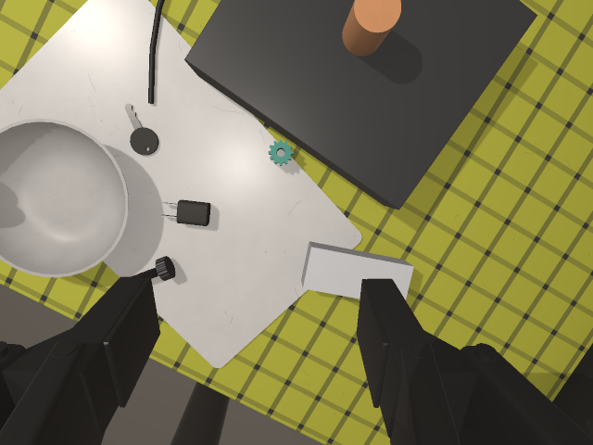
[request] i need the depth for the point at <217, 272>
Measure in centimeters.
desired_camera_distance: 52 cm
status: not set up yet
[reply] 38.9 cm
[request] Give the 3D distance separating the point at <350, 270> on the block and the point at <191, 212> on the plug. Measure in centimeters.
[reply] 17 cm
